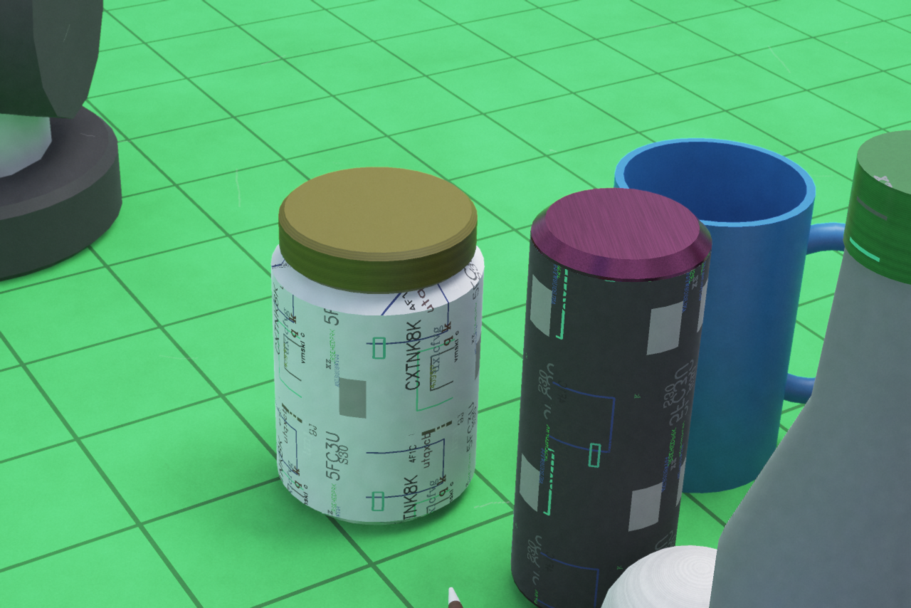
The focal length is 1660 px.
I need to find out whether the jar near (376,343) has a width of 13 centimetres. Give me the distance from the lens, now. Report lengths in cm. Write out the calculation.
Physical size ≈ 6.9 cm
Edges: (273, 345), (480, 345)
Size in pixels = 480 - 273 = 207 px
Distance = focal length × physical size / size in pixels = 1660 × 6.9 / 207 = 55.3 cm
